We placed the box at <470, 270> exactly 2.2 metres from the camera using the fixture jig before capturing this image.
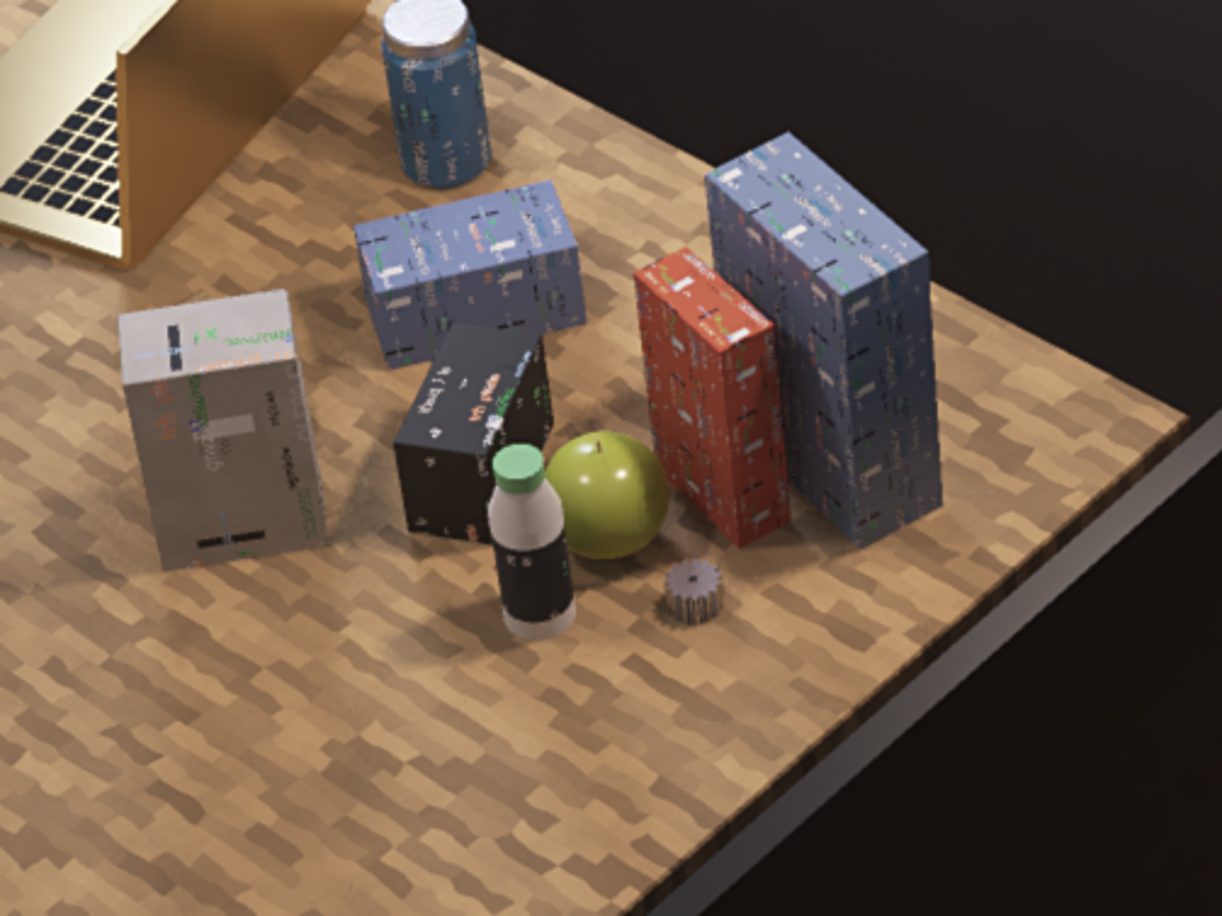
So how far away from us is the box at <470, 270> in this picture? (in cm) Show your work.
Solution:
Distance = 220.0 cm (given)
Answer: 220.0 cm
